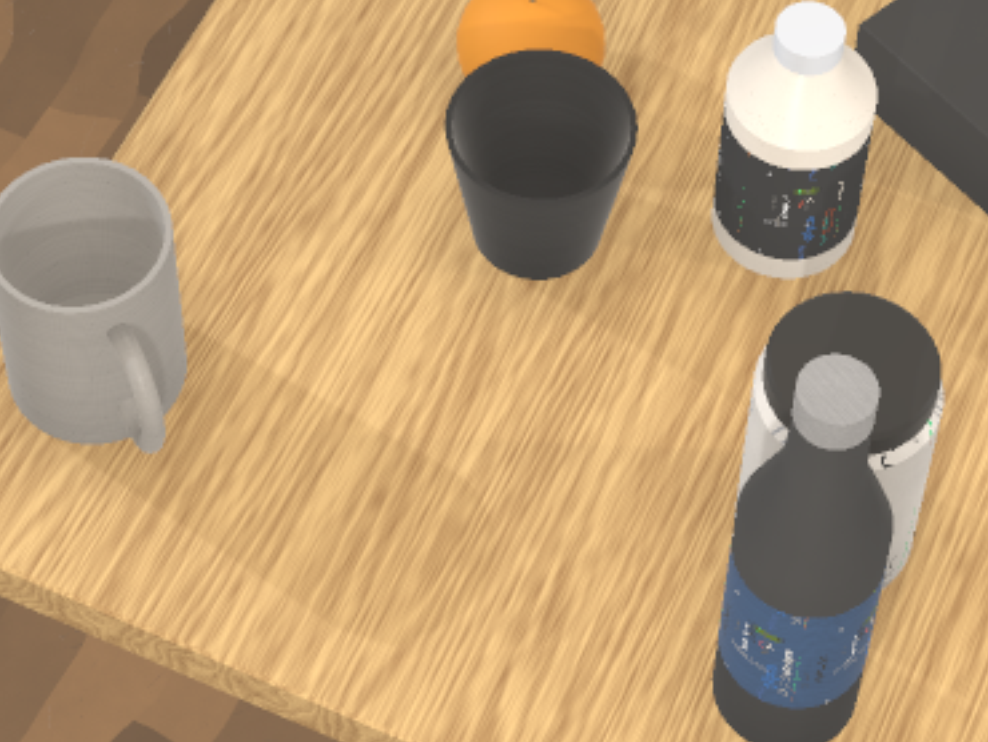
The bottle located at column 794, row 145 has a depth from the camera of 143cm.
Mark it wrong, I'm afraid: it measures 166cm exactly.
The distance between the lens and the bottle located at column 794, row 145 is 166cm.
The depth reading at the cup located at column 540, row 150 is 177cm.
